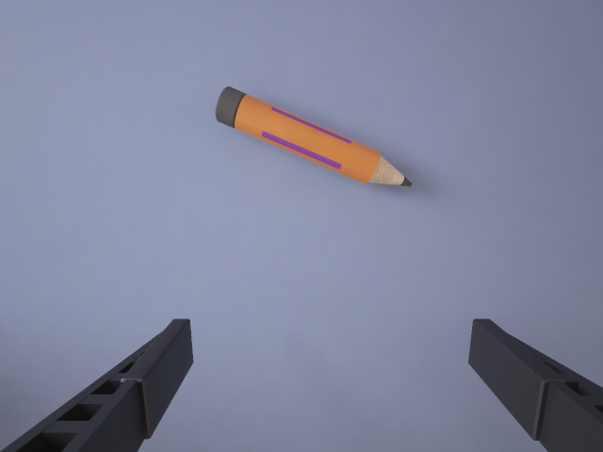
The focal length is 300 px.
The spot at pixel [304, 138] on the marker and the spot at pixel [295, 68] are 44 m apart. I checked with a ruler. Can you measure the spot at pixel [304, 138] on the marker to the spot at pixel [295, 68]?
Roughly 44 millimeters. The 44 m figure must have the wrong number or unit.
